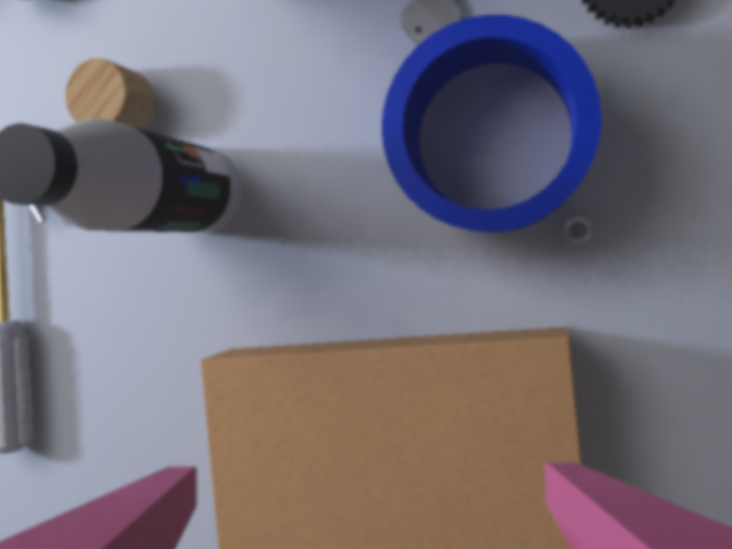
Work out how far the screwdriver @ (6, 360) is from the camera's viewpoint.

Measured from the camera, the screwdriver @ (6, 360) is 39.9 cm away.

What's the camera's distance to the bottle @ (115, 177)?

The bottle @ (115, 177) has a depth from the camera of 27.3 cm.

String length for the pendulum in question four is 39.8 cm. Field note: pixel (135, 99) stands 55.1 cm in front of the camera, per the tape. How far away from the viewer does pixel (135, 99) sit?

The camera is separated from pixel (135, 99) by 55.1 cm.

